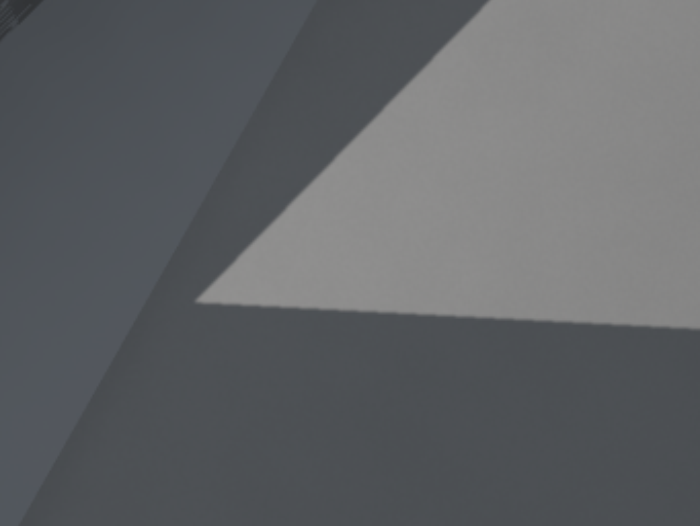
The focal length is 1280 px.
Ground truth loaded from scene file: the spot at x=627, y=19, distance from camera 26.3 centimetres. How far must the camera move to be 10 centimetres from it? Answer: It works out to 16.3 centimetres.
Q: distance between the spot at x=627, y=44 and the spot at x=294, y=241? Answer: 8 centimetres
